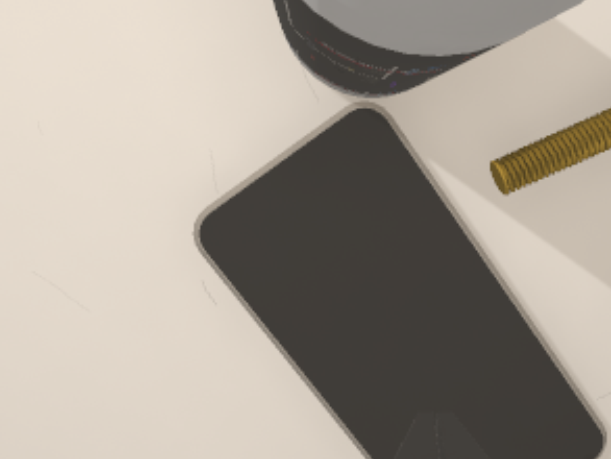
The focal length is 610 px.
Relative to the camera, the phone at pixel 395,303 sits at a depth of 188mm.
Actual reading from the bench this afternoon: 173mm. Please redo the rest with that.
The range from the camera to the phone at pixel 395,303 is 173mm.
